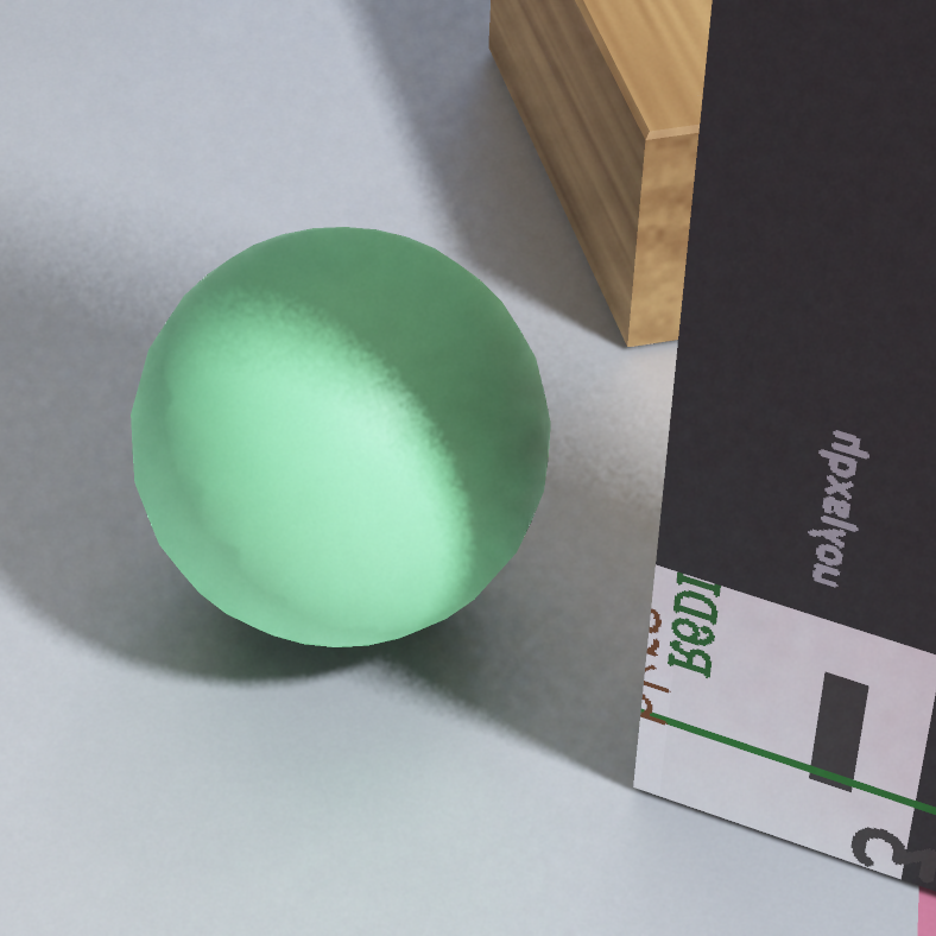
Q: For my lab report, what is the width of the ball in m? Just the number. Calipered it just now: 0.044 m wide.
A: 0.044
